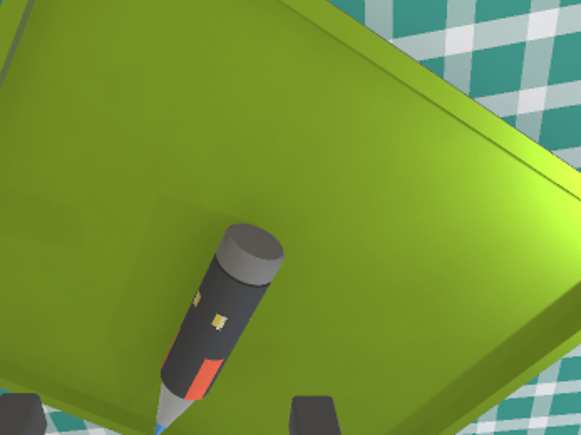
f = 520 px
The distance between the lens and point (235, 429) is 8.2 in.
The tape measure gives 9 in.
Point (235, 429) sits 9 in from the camera.
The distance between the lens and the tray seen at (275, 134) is 6.2 in.
